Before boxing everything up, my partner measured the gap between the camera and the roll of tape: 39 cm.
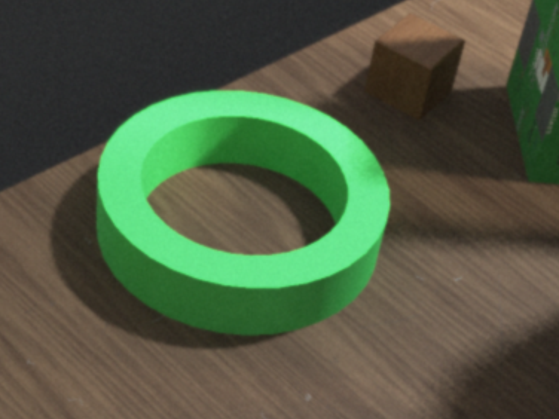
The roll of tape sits 39 cm from the camera.
